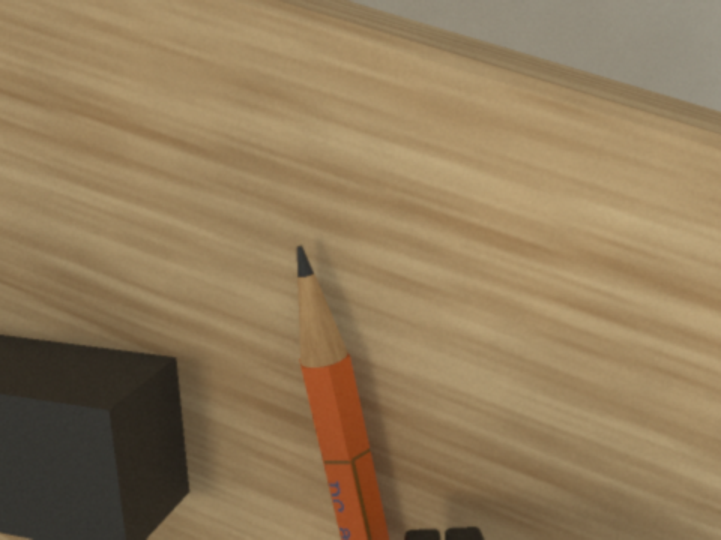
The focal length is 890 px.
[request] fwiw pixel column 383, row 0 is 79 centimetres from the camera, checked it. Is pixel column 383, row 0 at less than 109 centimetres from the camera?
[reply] yes
